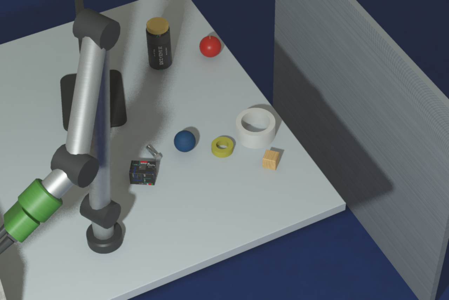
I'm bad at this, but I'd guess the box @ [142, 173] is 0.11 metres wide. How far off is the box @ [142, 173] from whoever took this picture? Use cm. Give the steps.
Actual span ≈ 6.8 cm
Edges: (129, 172), (156, 173)
Apparent span = √((156 - 129)² + (173 - 172)²) = 27 px
Focal length ≈ 1040 px
Depth = focal length · actual span / apparent span = 1040 · 6.8 / 27 = 261.9 cm
